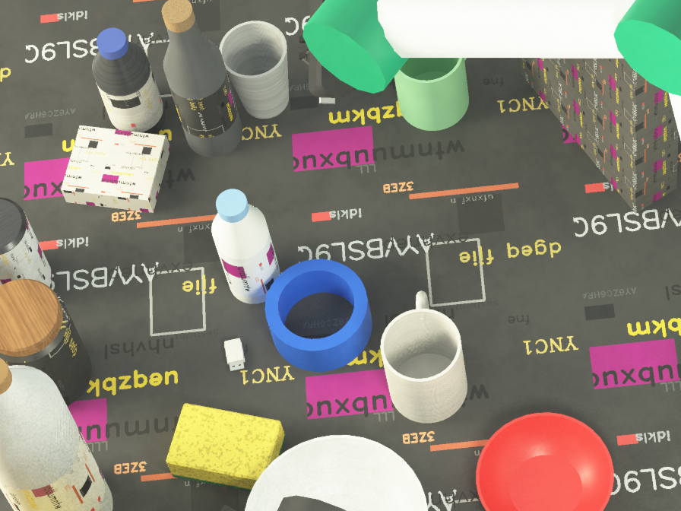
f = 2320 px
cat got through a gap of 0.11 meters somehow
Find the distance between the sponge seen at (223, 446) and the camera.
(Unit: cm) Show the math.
Physical size: about 7.2 cm
Endpoints: (218, 485), (232, 412)
Size in pixels = sqrt((232 - 218)^2 + (485 - 412)^2) = 74 px
Depth = focal length * physical size / size in pixels = 2320 * 7.2 / 74 = 225.7 cm
